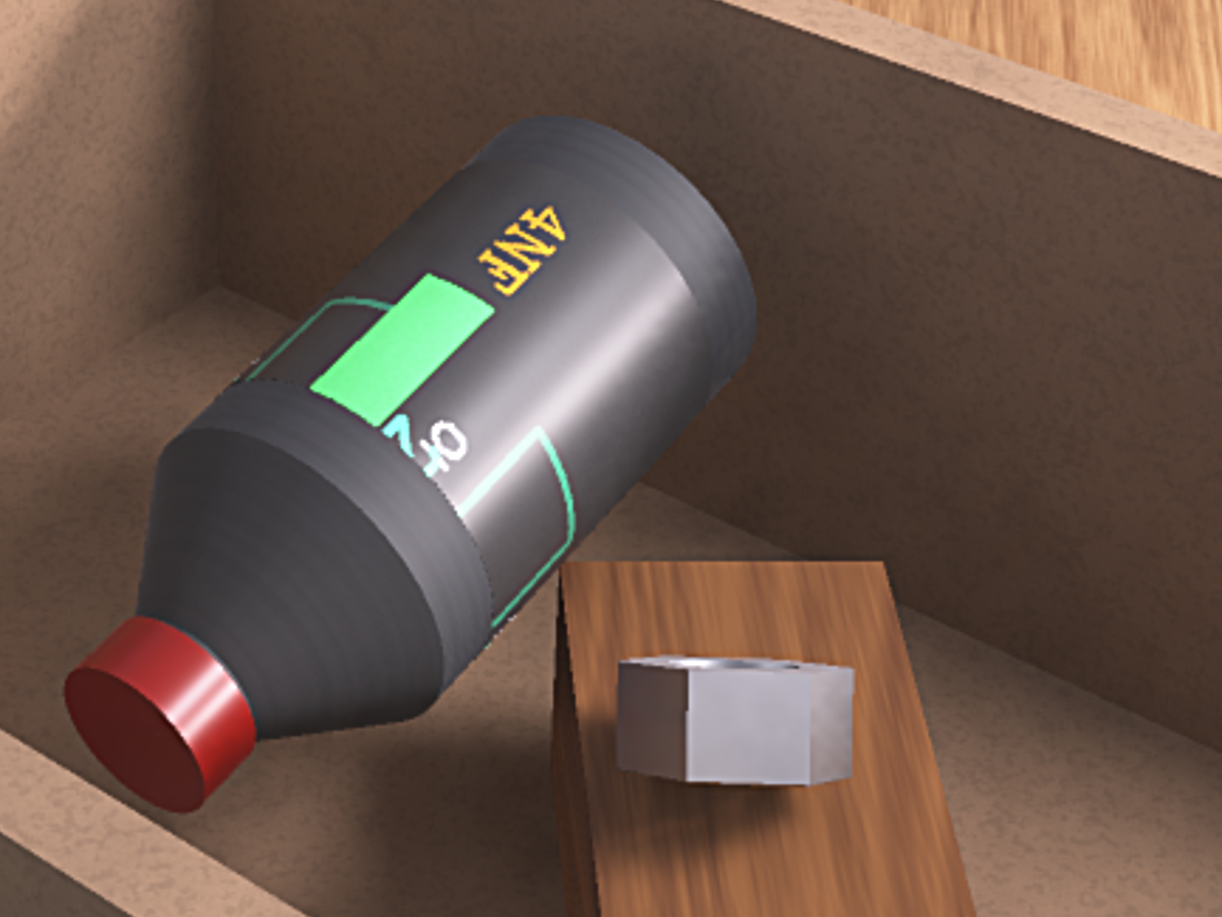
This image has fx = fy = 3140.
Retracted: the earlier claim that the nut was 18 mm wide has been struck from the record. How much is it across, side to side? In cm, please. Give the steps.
Distance from the camera ≈ 47.9 cm
Endpoints: (732, 781), (737, 657)
Size in pixels = sqrt((737 - 732)^2 + (781 - 657)^2) = 124 px
True size = distance from the camera * size in pixels / focal length = 47.9 * 124 / 3140 = 1.9 cm
